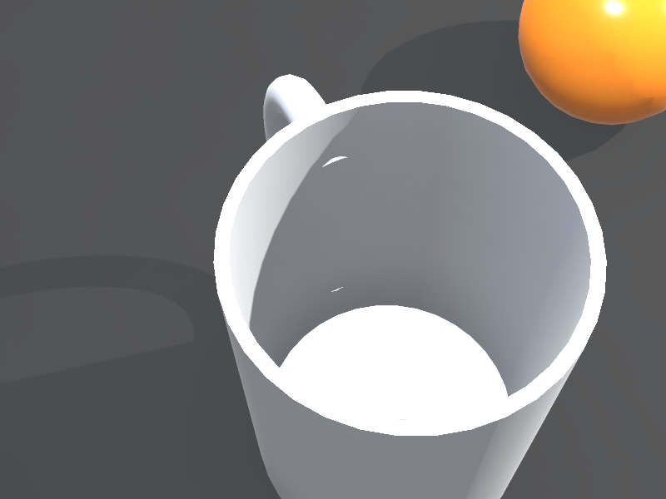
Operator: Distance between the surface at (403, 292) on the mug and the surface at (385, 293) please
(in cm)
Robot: 0.6
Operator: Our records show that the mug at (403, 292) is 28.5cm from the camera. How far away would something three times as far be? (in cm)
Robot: 85.5
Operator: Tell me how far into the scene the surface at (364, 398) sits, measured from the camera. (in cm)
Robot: 28
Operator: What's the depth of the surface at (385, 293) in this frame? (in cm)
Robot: 28.6
